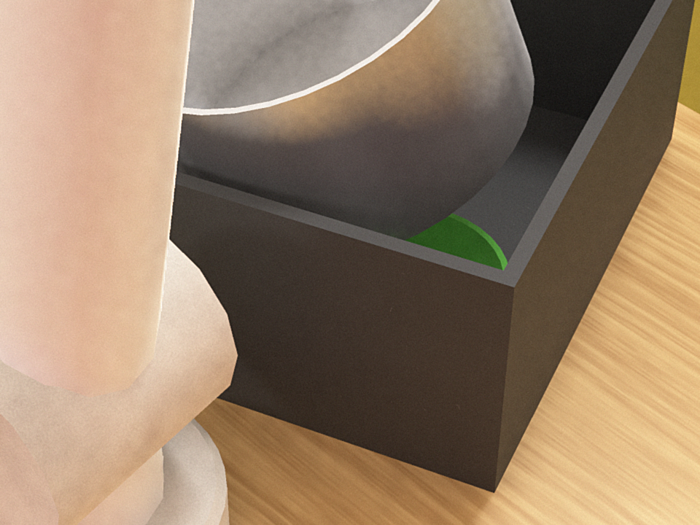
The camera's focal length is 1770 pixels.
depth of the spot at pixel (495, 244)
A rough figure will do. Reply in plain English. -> Along the camera's viewing axis, the spot at pixel (495, 244) is 0.81 m out.
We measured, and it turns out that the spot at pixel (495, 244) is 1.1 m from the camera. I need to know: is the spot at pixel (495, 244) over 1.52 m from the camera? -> No.
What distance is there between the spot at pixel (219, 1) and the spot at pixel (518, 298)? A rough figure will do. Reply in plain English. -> Taking depth into account, the spot at pixel (219, 1) and the spot at pixel (518, 298) are 0.33 m apart.
